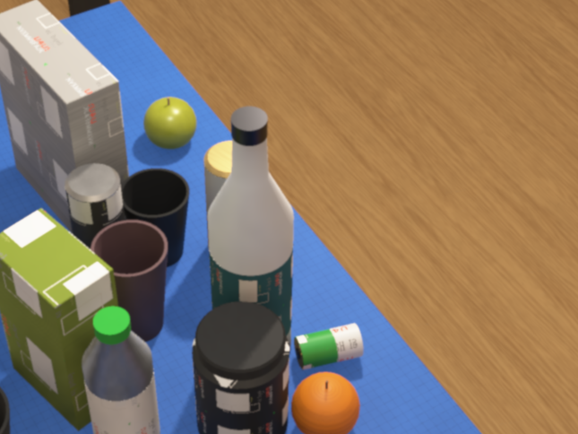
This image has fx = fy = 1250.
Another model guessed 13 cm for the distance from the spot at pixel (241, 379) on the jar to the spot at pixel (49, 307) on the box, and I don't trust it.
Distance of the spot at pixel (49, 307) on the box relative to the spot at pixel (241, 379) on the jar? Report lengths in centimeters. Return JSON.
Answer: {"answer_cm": 17.1}
